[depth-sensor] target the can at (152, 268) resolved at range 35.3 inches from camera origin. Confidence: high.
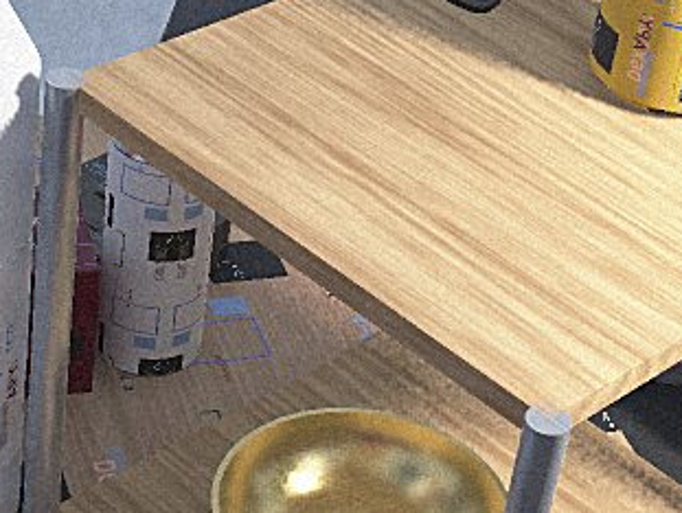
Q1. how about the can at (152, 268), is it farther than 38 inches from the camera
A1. nope

